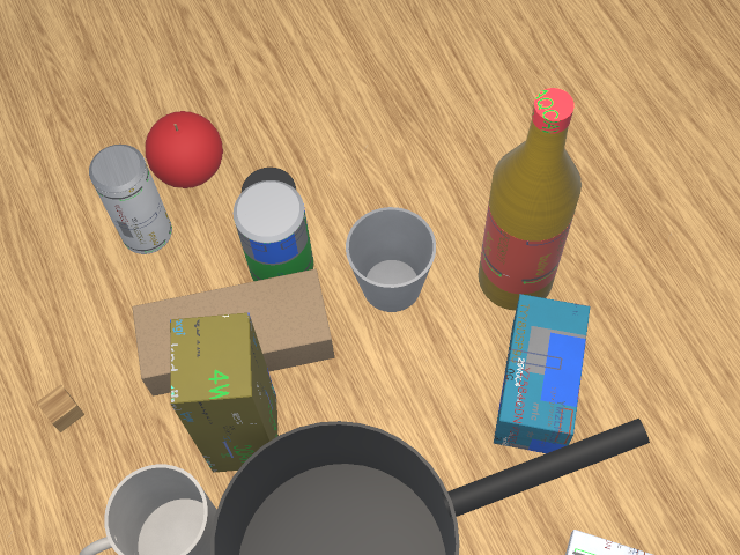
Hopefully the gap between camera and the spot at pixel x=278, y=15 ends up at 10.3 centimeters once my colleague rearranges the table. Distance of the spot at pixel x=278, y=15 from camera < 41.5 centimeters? nope
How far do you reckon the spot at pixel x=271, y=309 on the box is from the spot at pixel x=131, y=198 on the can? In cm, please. approx. 16.7 centimeters
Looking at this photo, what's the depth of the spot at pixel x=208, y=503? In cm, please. approx. 87.1 centimeters
